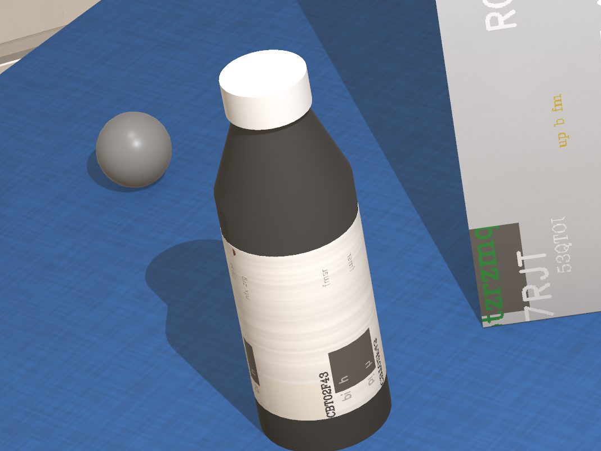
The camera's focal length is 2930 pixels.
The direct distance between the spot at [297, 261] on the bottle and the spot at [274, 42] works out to 30.6cm.
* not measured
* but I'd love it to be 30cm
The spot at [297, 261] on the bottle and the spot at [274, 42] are 30.6cm apart.
